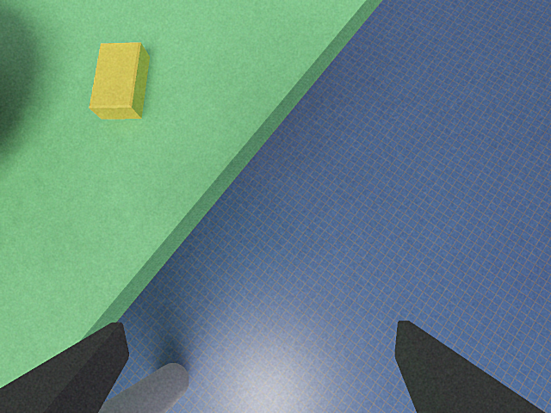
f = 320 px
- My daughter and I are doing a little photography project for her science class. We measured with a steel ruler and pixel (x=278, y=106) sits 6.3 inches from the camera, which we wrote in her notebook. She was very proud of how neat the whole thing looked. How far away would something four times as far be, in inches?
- That comes to 25.2 inches.
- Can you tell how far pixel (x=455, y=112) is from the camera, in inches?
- The depth is 29 inches.
